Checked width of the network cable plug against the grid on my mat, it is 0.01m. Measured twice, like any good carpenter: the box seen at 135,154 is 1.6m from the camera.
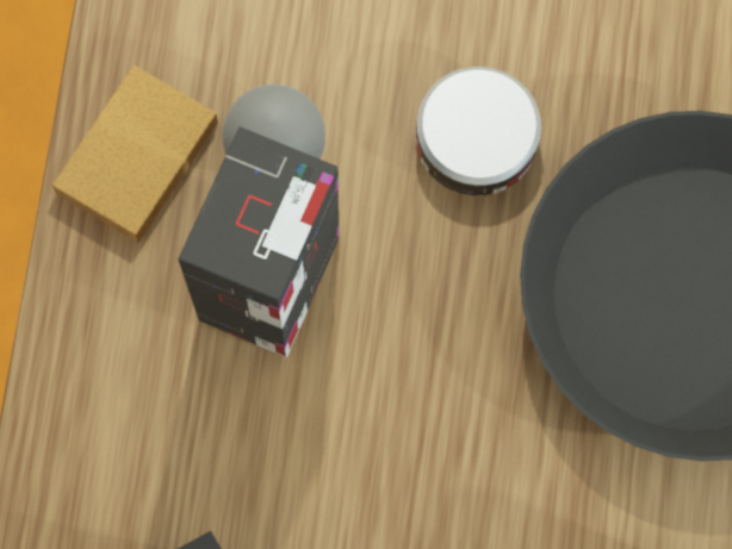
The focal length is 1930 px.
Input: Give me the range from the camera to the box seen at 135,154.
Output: 1.6m
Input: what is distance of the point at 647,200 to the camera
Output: 1.62m
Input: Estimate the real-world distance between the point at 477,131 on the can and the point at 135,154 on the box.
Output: 0.28m
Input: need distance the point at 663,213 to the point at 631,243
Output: 0.04m
